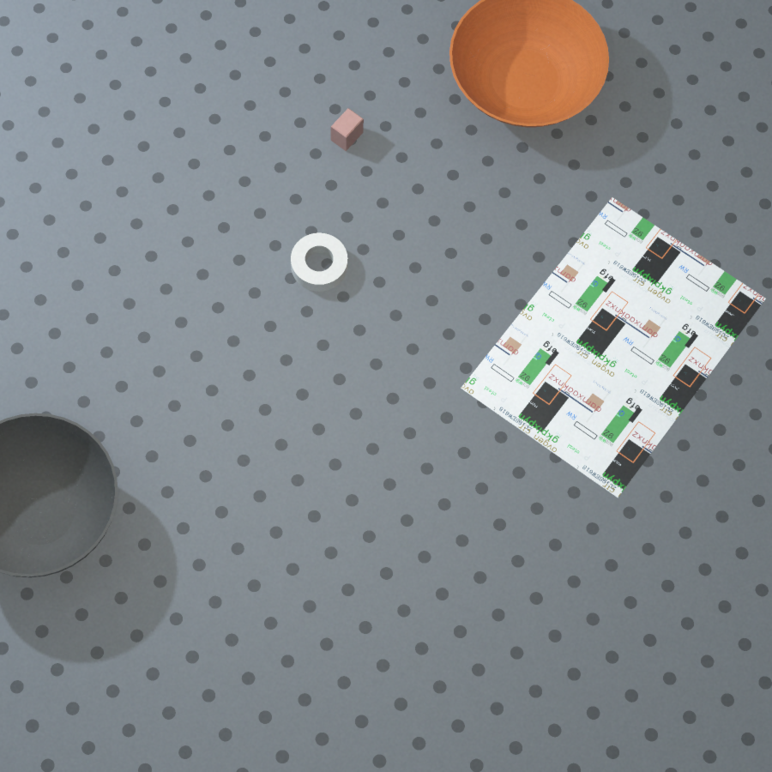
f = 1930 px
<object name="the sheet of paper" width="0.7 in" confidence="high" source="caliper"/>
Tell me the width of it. About 0.7 ft, going by the photo. Is 0.7 in a typo?
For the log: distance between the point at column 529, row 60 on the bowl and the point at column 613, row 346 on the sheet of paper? 1.2 ft
